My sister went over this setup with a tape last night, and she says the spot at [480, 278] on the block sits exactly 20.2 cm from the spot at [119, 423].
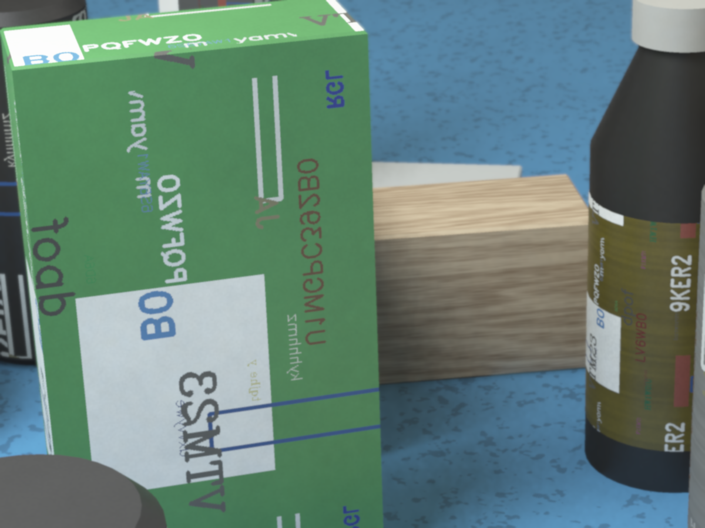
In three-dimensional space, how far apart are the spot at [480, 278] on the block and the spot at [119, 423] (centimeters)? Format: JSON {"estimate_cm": 20.2}
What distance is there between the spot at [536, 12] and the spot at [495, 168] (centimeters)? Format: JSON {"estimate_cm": 38.5}
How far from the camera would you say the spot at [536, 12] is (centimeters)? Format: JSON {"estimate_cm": 121.3}
